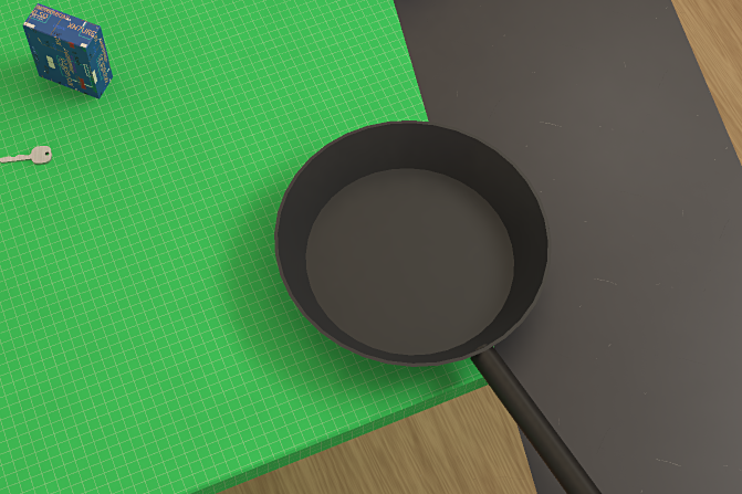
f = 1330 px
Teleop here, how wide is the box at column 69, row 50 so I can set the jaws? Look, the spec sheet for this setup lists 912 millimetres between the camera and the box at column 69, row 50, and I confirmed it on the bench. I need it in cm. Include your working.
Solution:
Distance from the camera = 91.2 cm (your figure)
Opposite edges: (26, 34), (110, 66)
Size in pixels = √((110 - 26)² + (66 - 34)²) = 90 px
True size = distance from the camera · size in pixels / focal length = 91.2 · 90 / 1330 = 6.2 cm
